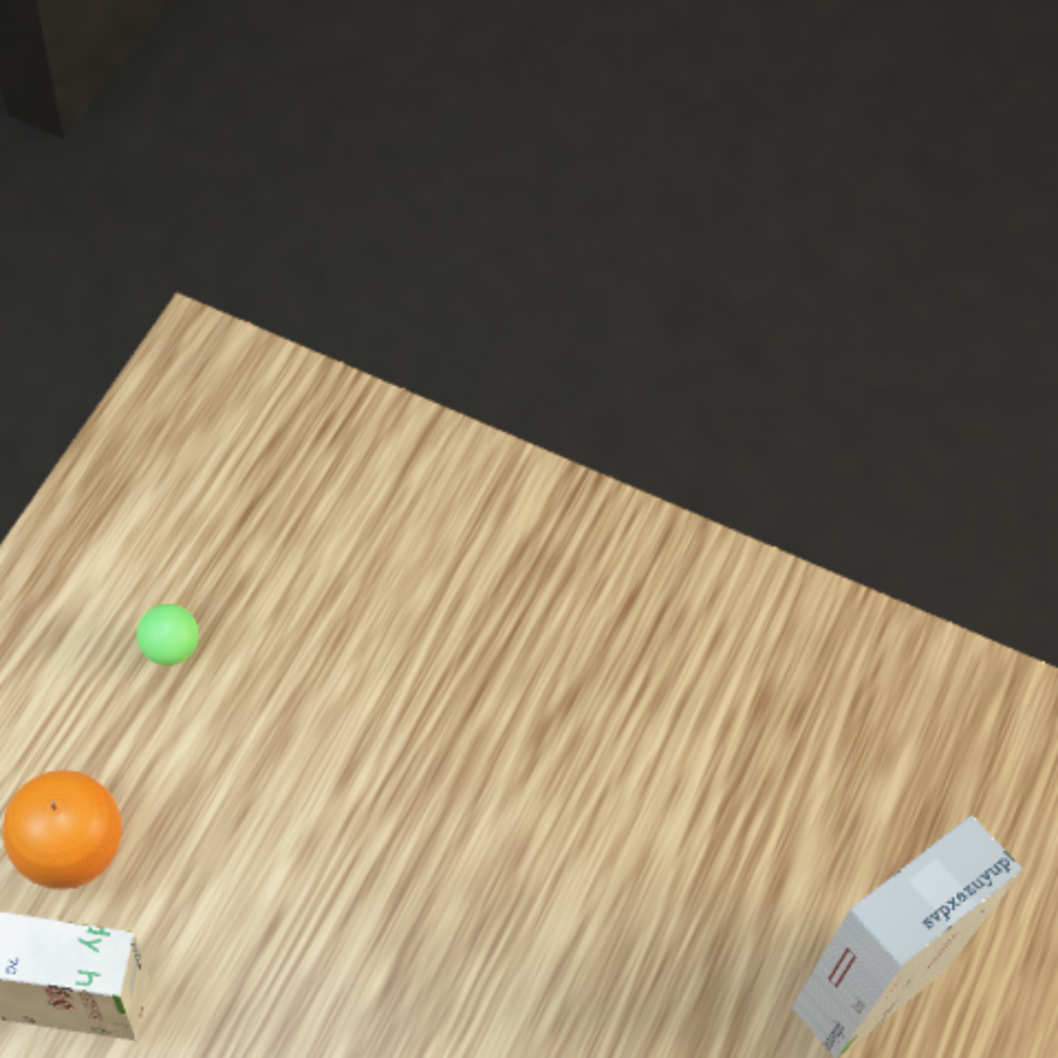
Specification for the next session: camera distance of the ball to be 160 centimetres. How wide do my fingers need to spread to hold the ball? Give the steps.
Distance ≈ 129.5 cm
Edge pixels: (137, 634), (197, 634)
Size in the image = 197 − 137 = 60 px
Focal length ≈ 2040 px
Actual size = distance × size in the image / focal length = 129.5 × 60 / 2040 = 3.8 cm
